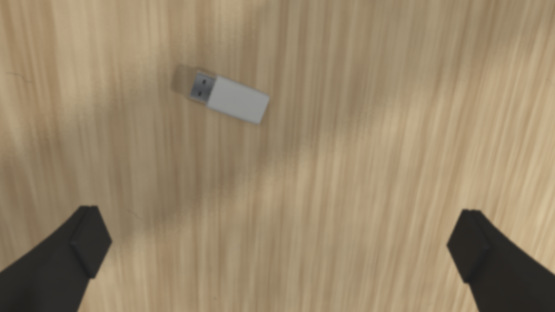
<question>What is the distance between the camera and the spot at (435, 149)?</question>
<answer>0.287 meters</answer>
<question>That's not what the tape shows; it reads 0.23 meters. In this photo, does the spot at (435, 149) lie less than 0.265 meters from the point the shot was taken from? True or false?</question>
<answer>True</answer>
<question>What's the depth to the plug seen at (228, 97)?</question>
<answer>0.168 meters</answer>
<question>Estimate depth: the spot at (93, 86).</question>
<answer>0.156 meters</answer>
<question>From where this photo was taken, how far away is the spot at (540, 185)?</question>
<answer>0.275 meters</answer>
